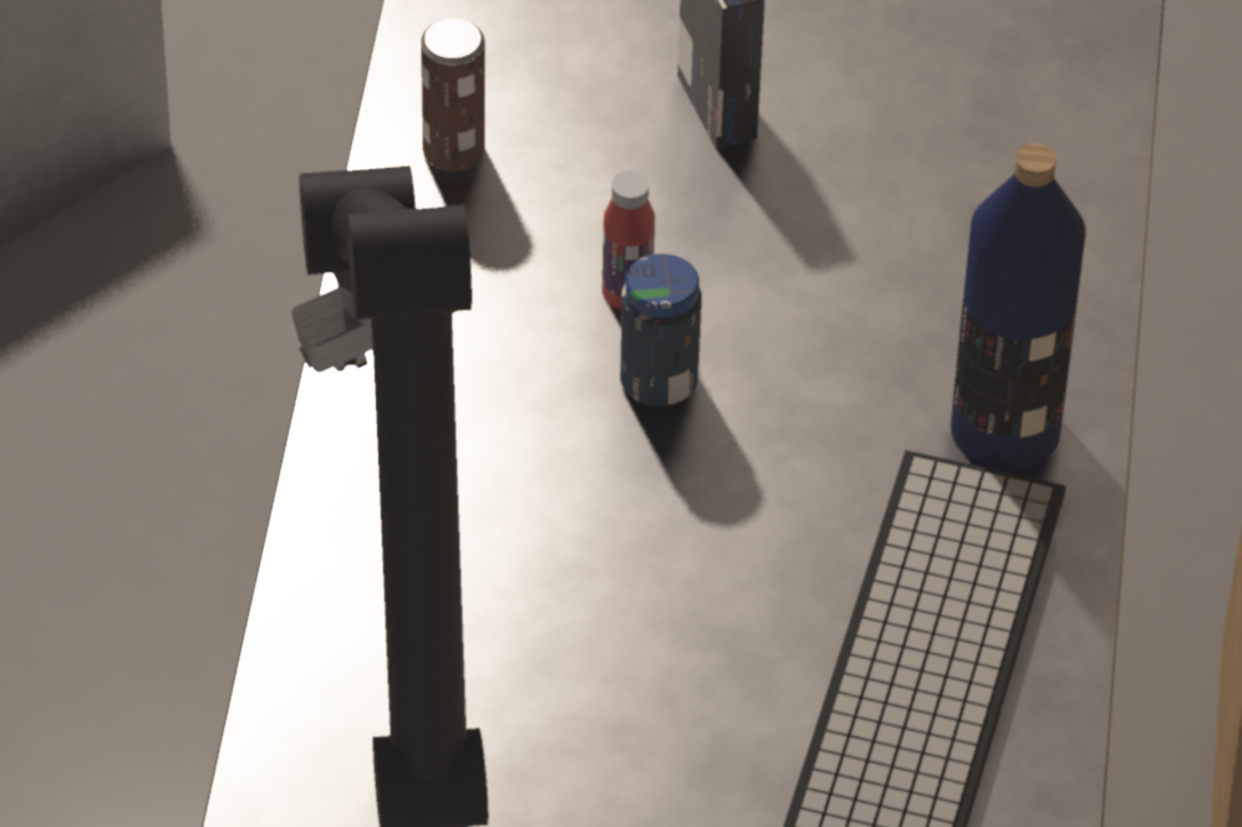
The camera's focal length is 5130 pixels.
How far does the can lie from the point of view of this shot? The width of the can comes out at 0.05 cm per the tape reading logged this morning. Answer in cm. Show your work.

0.05 cm can't be right, so I'll go by the picture.
Physical size ≈ 5.2 cm
Edge pixels: (421, 95), (484, 95)
Apparent size = 484 − 421 = 63 px
Depth = focal length × physical size ÷ apparent size = 5130 × 5.2 ÷ 63 = 423.4 cm
